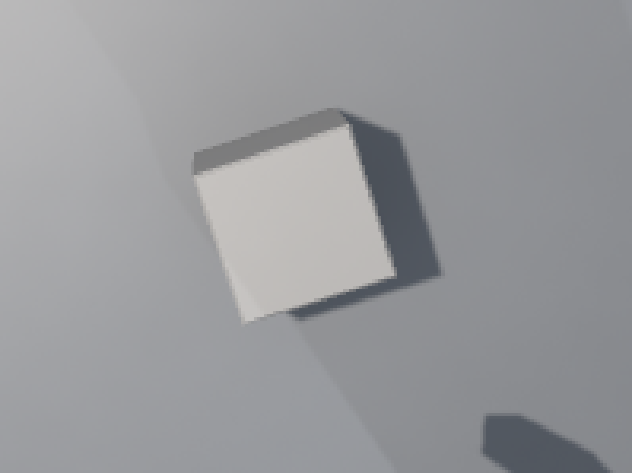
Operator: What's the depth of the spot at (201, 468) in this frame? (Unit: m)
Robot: 0.357
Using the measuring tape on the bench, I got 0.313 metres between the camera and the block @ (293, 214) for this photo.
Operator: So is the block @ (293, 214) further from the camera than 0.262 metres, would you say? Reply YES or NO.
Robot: YES.
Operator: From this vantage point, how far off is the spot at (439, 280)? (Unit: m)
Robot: 0.368
